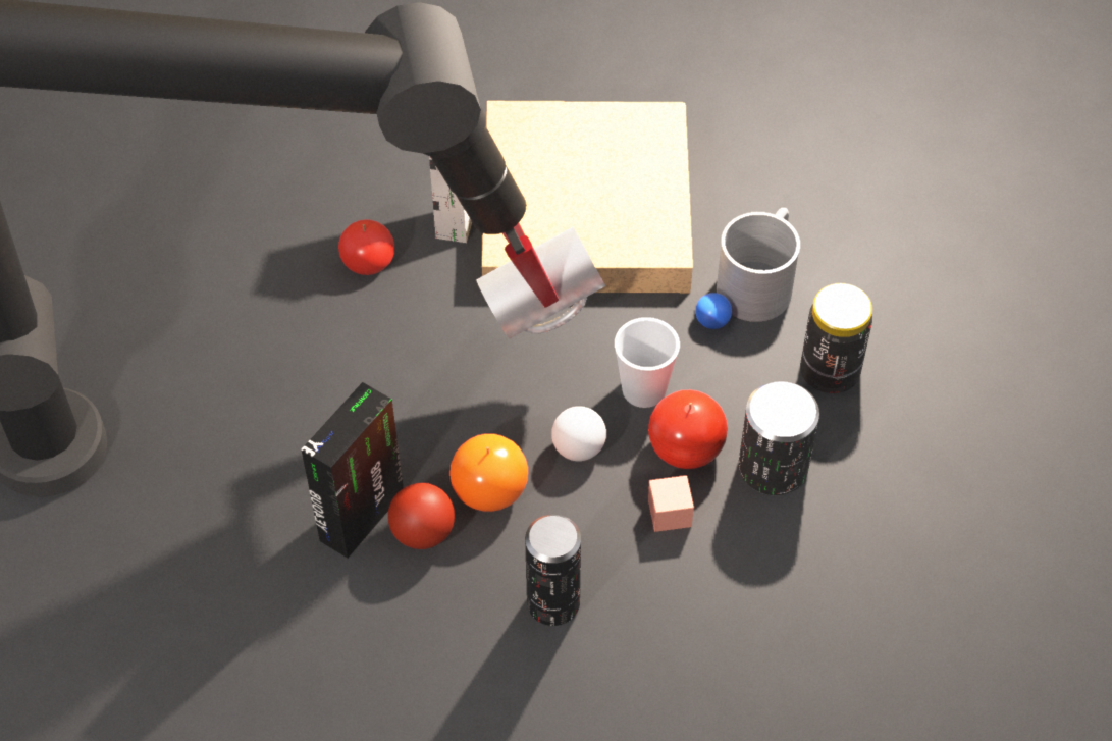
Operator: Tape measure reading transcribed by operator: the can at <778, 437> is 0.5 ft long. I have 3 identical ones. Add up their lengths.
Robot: 1.5 ft.
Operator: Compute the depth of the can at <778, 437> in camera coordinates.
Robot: About 7.8 ft.
